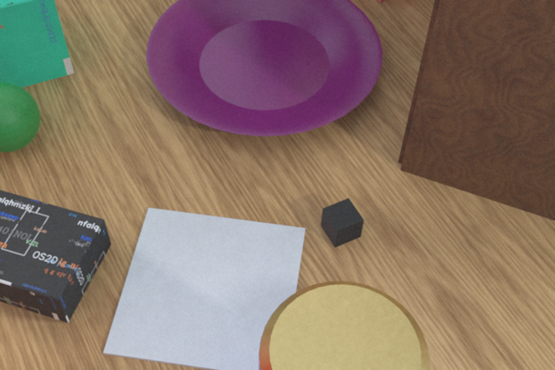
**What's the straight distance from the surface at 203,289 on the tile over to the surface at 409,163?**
Roughly 0.158 m

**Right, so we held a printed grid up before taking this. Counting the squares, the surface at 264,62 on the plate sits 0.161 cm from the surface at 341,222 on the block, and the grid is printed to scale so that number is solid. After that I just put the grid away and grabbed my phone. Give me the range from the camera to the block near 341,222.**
Roughly 0.449 m

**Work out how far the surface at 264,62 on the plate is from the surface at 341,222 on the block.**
Roughly 0.161 m. The 0.161 cm figure must have the wrong number or unit.

